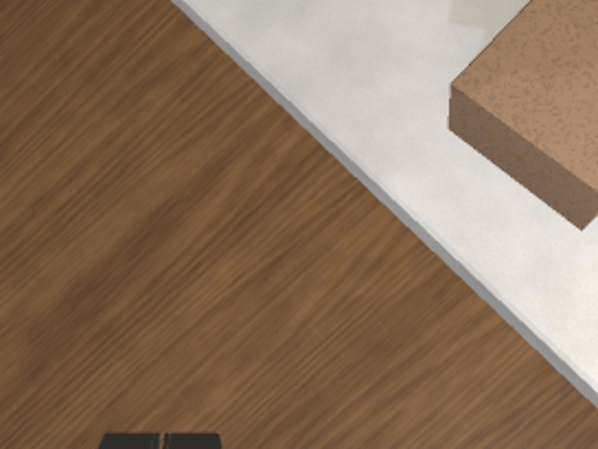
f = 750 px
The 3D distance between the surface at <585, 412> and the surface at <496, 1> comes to 25.4 inches.
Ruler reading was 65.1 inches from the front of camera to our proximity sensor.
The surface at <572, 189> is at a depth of 10.5 inches.
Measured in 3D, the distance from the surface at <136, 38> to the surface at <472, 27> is 32.3 inches.
